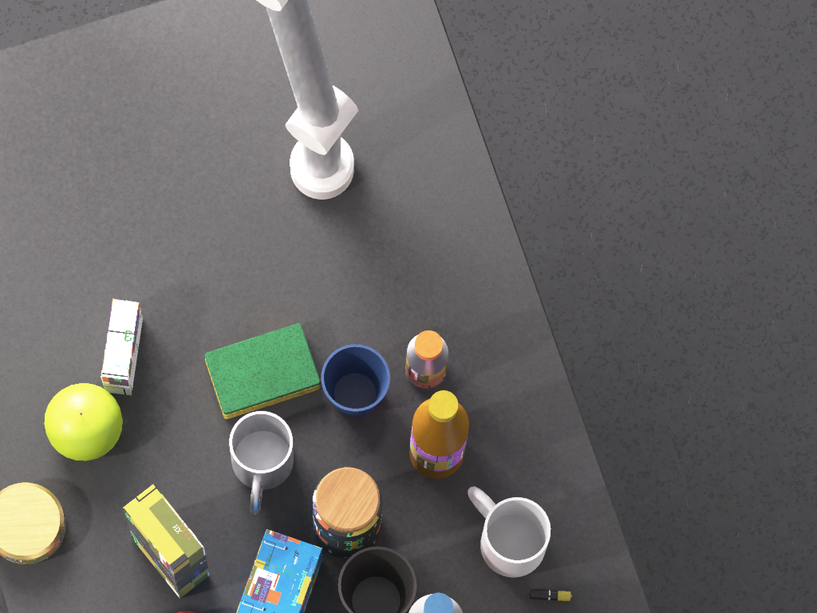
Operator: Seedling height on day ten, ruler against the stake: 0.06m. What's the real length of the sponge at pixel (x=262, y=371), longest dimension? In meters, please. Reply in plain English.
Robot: The span of the sponge at pixel (x=262, y=371) along its longest direction is 0.11m.
